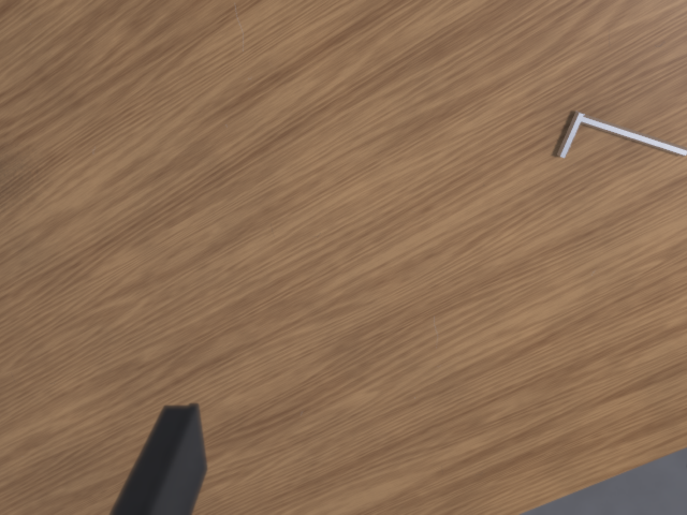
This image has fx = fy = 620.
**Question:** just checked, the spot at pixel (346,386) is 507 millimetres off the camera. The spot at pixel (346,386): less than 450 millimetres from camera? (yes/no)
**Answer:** no

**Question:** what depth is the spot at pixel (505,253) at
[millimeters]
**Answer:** 449 millimetres

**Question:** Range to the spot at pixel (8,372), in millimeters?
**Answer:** 525 millimetres

